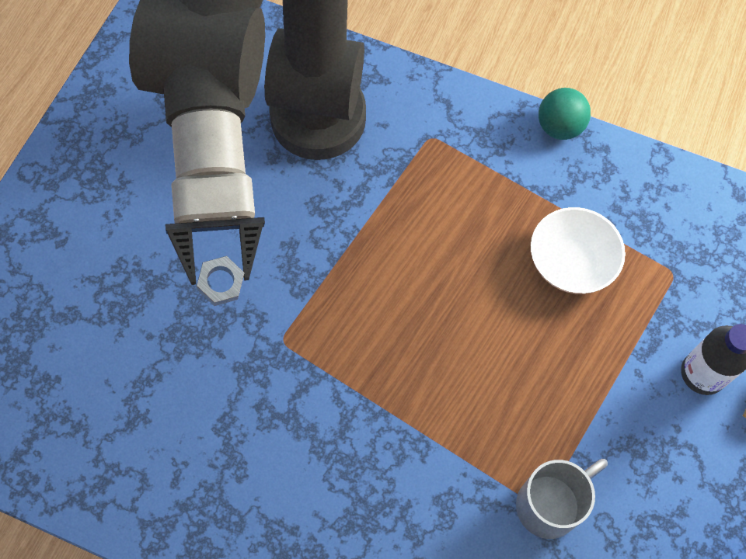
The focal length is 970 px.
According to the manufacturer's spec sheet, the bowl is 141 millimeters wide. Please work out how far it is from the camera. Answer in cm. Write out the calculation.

Actual size ≈ 14.1 cm (given)
Opposite edges: (531, 250), (624, 250)
Apparent size = 624 - 531 = 93 px
Distance = focal length * actual size / apparent size = 970 * 14.1 / 93 = 147.1 cm
